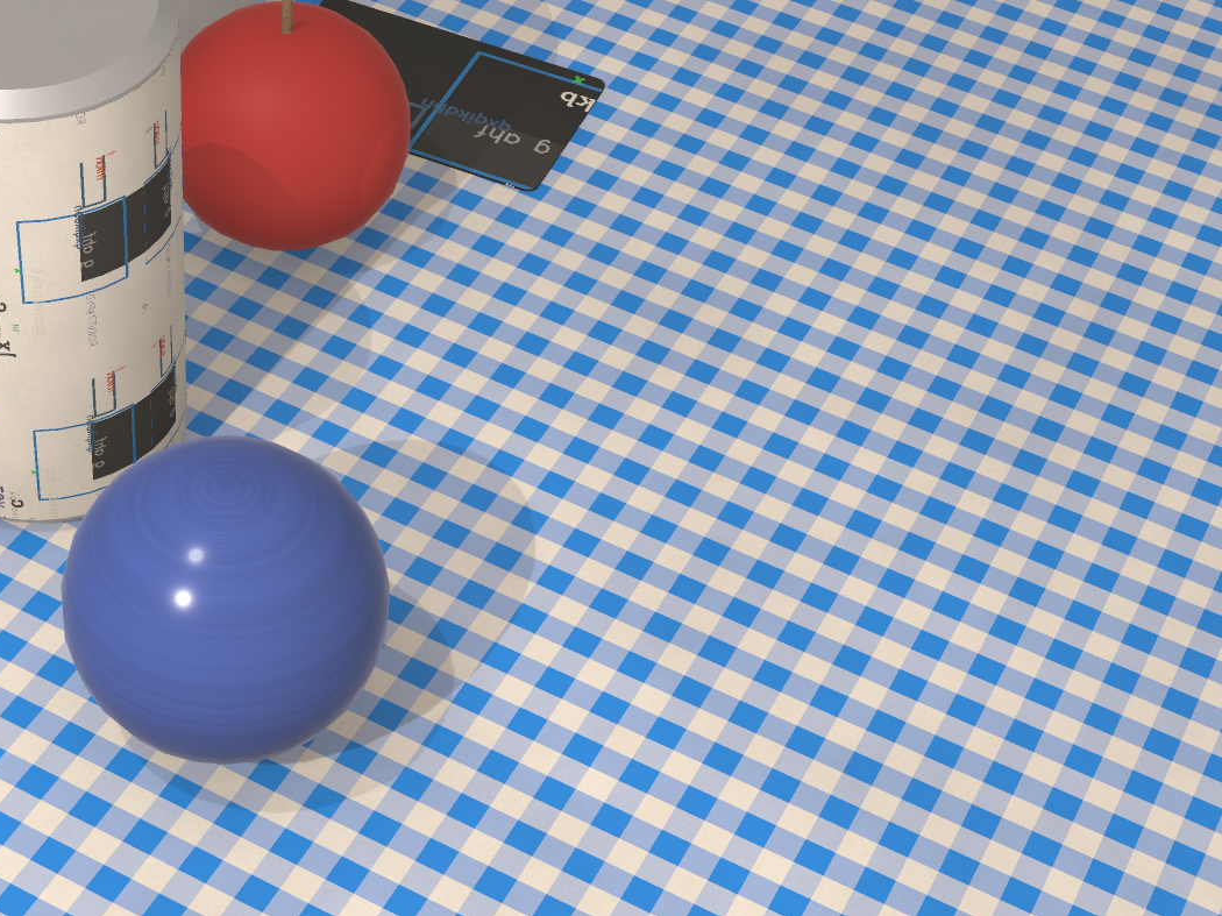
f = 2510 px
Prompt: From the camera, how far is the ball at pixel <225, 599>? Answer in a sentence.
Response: The camera sees the ball at pixel <225, 599> at a depth of 18.8 inches.

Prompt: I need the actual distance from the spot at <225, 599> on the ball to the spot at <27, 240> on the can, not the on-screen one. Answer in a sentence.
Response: A string stretched from the spot at <225, 599> on the ball to the spot at <27, 240> on the can would measure 3.4 inches.

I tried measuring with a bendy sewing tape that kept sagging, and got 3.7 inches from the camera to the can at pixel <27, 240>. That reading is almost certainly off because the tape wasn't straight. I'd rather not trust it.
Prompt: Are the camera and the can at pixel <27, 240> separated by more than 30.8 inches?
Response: No

